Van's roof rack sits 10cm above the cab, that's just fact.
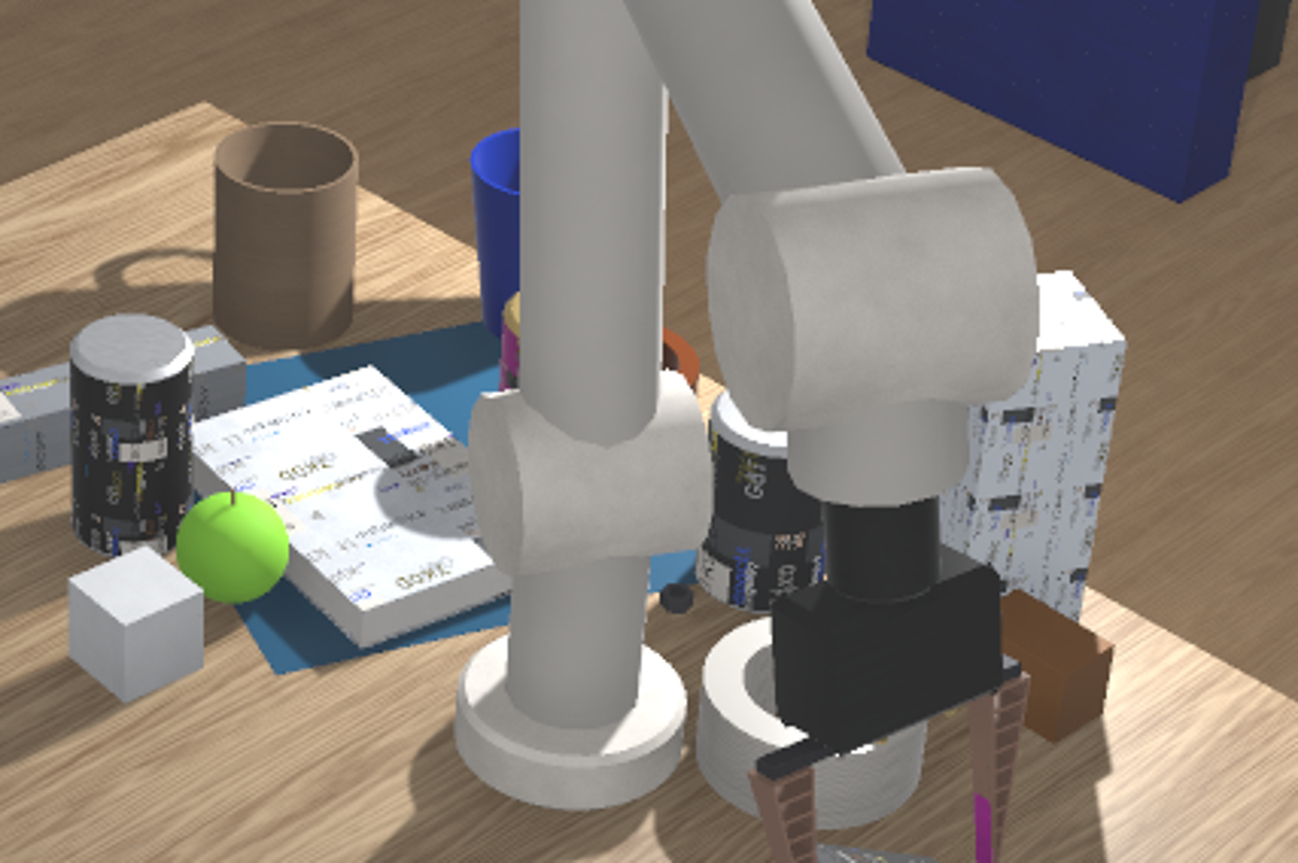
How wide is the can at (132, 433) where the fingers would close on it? 6cm
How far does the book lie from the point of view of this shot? 203cm
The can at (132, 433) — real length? 13cm
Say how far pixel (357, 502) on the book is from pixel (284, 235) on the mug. 20cm
